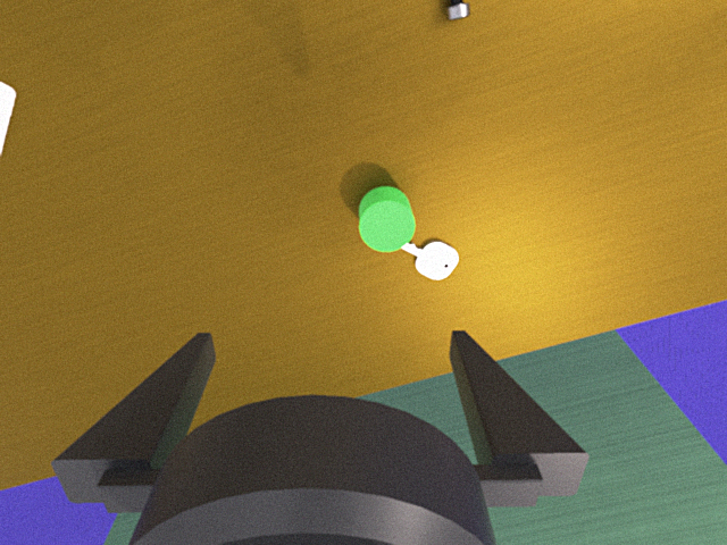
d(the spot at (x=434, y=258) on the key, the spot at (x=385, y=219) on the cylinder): 5.6cm.
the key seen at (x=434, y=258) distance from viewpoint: 31.4cm.
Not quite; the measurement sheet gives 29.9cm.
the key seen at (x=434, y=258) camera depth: 29.9cm.
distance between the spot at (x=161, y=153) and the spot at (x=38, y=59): 7.2cm.
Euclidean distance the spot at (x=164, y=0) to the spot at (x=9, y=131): 11.6cm.
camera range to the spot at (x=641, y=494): 56.2cm.
